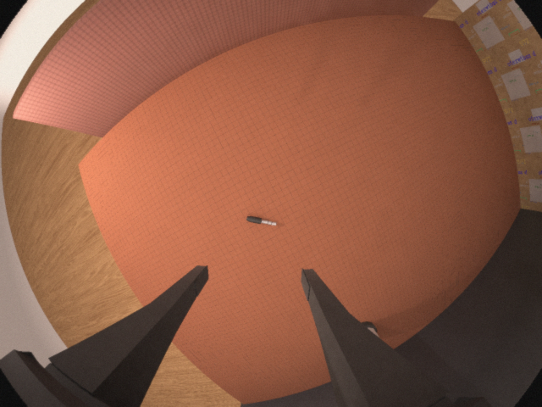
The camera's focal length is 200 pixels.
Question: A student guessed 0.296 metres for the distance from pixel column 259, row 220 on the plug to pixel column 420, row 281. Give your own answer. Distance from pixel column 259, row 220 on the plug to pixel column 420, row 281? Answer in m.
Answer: roughly 0.478 metres

